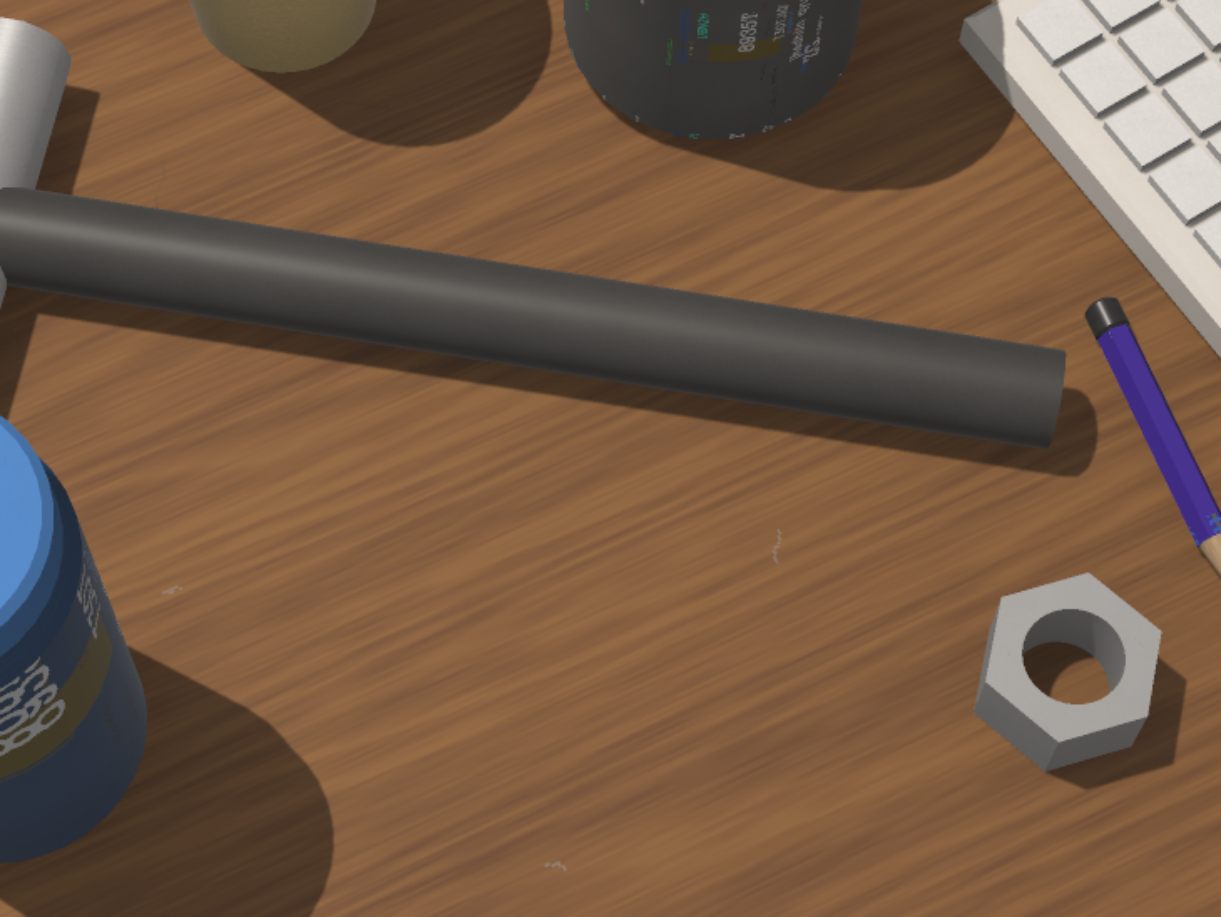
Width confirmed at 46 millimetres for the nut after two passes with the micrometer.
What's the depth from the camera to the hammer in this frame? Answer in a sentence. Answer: The camera is 783 millimetres from the hammer.
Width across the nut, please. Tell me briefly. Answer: 46 millimetres
